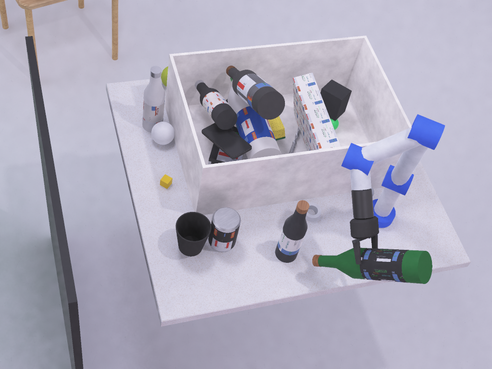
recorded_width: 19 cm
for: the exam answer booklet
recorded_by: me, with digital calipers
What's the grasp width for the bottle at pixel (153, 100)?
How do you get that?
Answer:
Depth ≈ 209.7 cm
Edge pixels: (143, 98), (164, 99)
Size in the image = √((164 - 143)² + (99 - 98)²) = 21 px
Focal length ≈ 750 px
Real size = depth × size in the image / focal length = 209.7 × 21 / 750 = 5.9 cm
